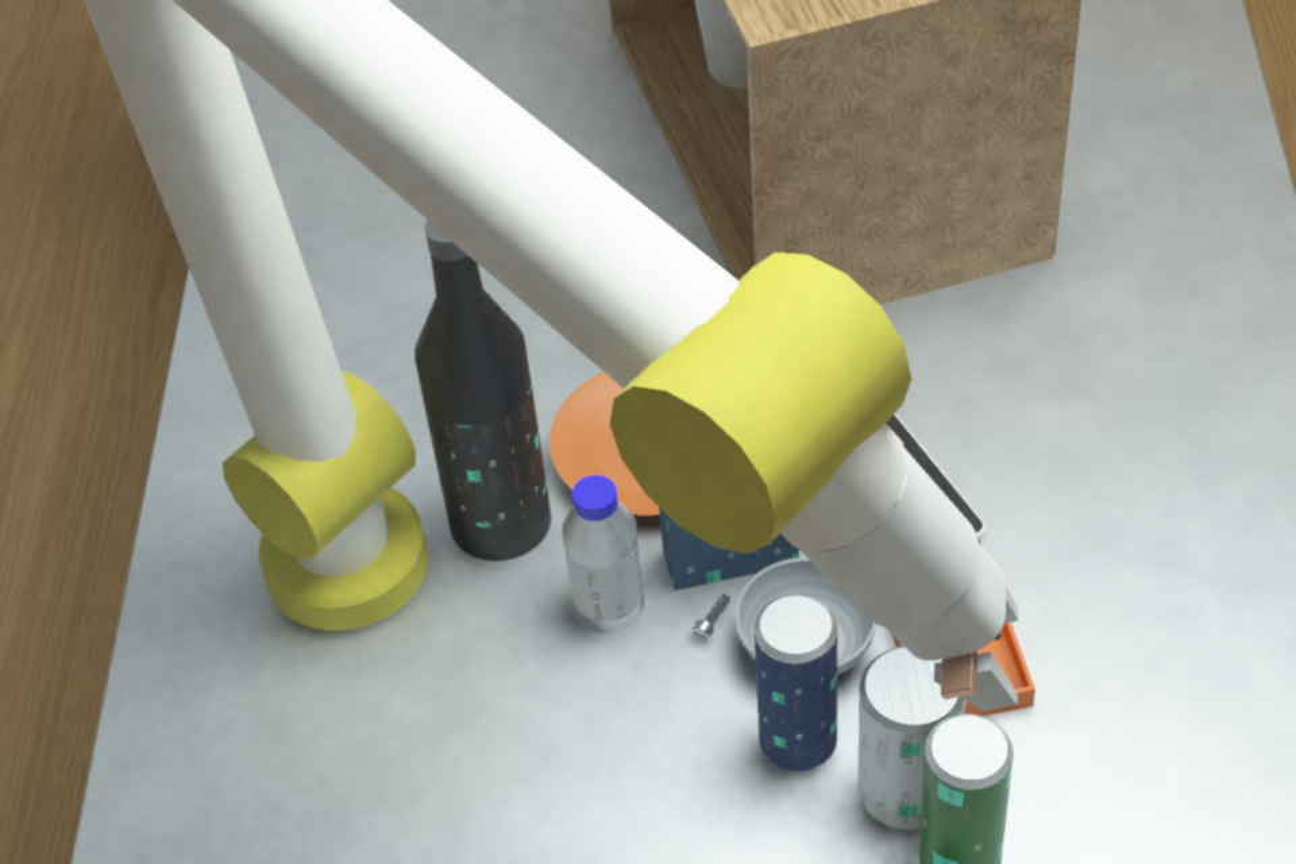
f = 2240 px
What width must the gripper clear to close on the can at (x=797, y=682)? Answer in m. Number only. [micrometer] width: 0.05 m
0.05
